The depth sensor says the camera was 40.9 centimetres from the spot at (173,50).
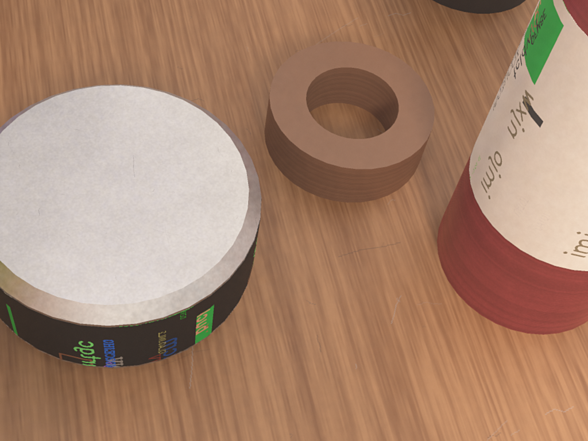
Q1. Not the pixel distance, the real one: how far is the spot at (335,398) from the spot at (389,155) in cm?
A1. It comes to 9.6 centimetres.

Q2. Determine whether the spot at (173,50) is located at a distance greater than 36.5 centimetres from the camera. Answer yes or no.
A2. yes

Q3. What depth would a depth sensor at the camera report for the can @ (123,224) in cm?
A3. 30.7 centimetres.

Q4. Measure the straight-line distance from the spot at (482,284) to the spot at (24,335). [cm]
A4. Straight line: 16.3 centimetres.

